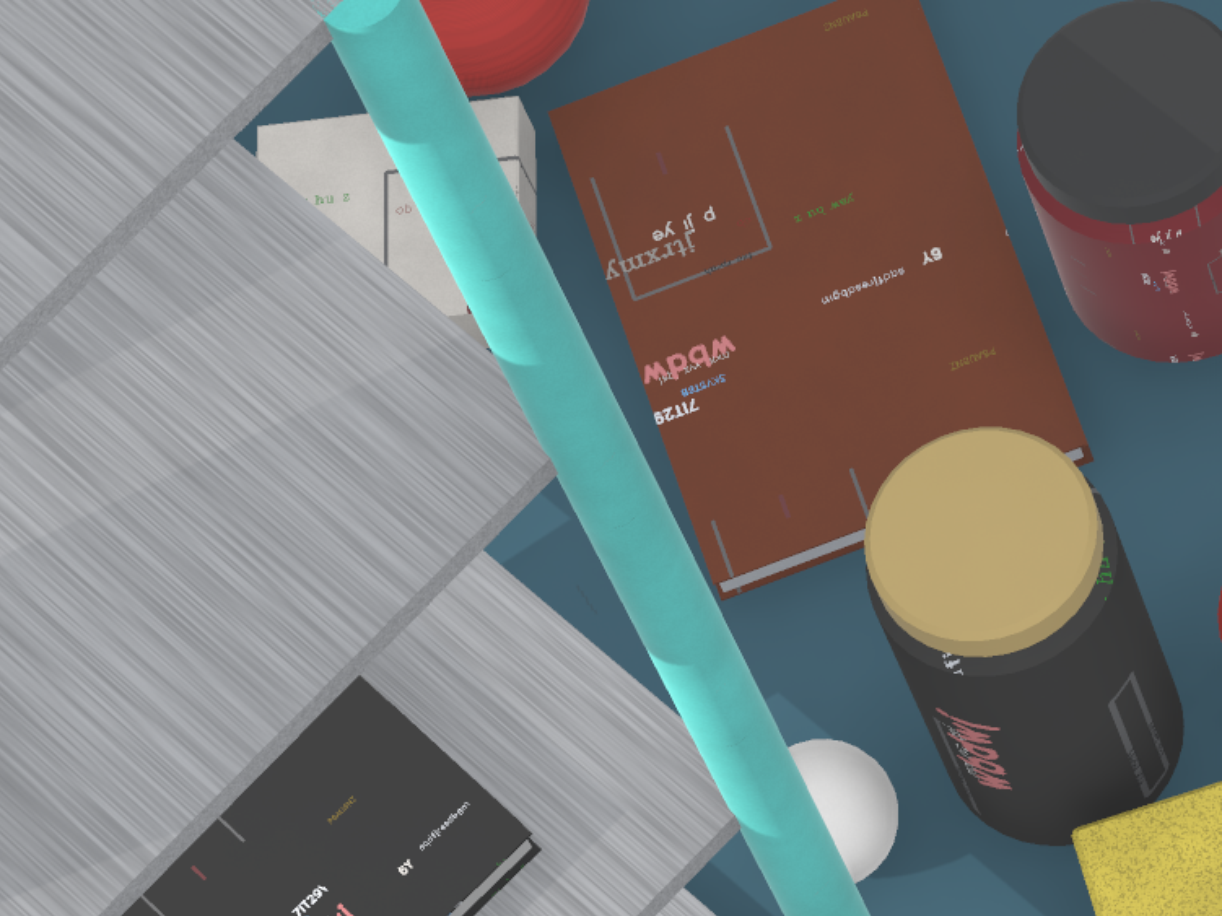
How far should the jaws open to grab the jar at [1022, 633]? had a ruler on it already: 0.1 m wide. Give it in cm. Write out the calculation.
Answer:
Real span ≈ 10.0 cm (as stated)
Answer: 10.0 cm
